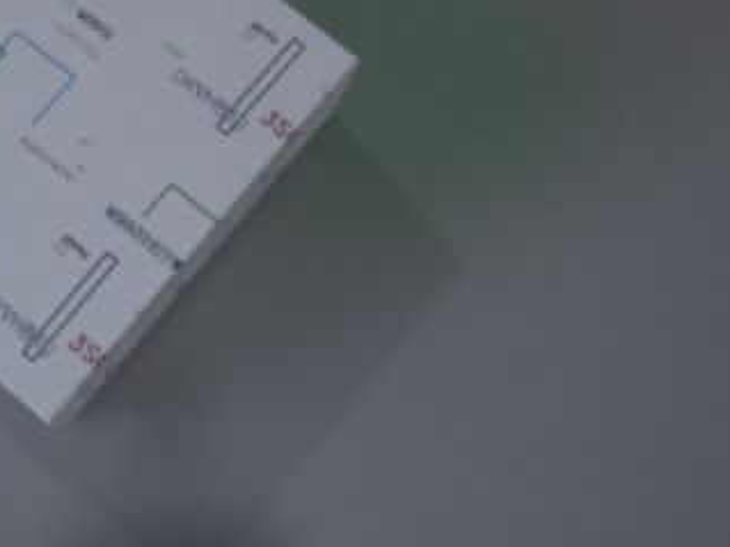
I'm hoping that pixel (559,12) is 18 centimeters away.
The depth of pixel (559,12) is 26 centimeters.
